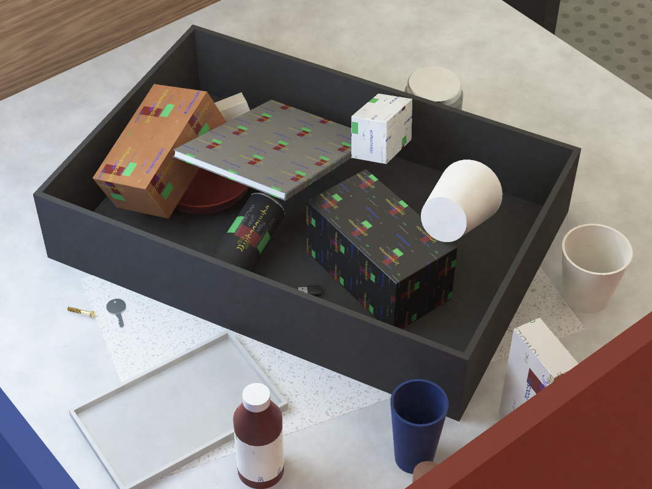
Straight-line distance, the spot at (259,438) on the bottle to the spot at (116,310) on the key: 0.3 meters.
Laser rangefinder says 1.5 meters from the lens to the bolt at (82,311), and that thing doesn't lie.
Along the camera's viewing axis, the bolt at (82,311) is 1.5 meters out.
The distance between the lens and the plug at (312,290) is 1.5 meters.
